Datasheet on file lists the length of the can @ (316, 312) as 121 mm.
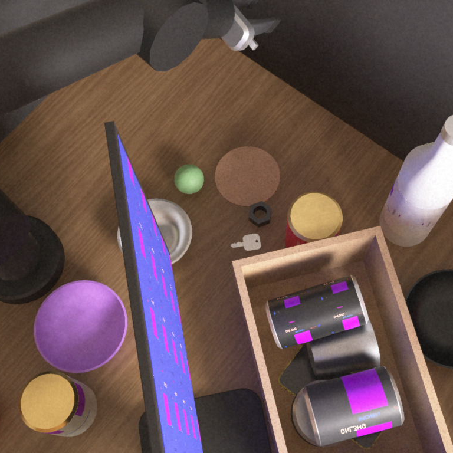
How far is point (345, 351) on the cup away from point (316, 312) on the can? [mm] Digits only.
73
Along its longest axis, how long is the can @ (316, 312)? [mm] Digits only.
121
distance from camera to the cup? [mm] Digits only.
883
